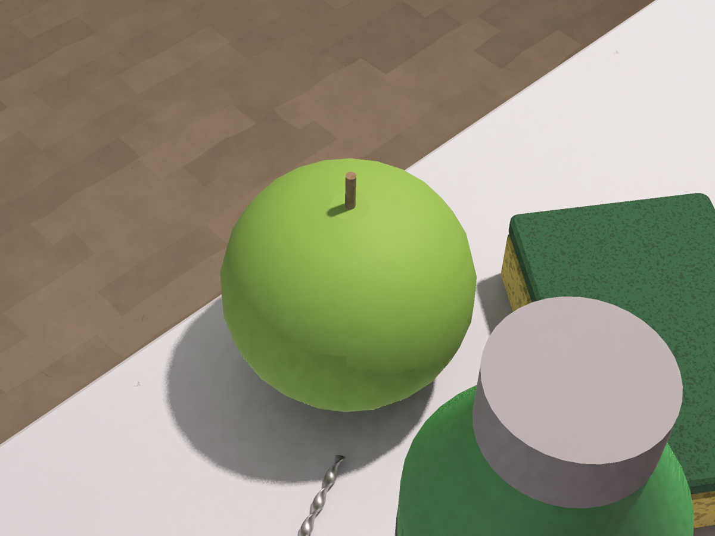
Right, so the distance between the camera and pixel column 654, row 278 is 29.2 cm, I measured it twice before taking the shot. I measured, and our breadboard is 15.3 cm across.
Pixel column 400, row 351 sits 26.1 cm from the camera.
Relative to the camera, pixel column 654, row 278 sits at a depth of 29.2 cm.
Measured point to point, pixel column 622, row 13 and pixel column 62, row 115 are 78.1 cm apart.
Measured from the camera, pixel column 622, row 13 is 171.4 cm away.
